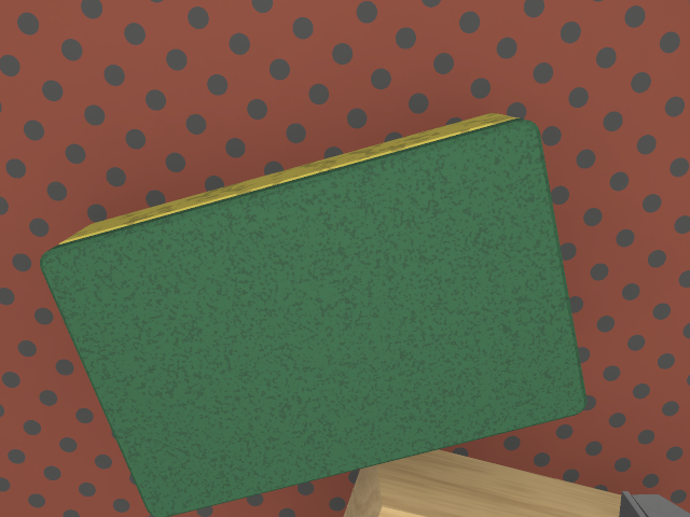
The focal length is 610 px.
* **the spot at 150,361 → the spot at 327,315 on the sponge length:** 0.04 meters
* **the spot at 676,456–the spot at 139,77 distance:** 0.17 meters
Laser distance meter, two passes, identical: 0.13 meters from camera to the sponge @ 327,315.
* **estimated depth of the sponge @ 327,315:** 0.13 meters
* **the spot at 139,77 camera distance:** 0.14 meters
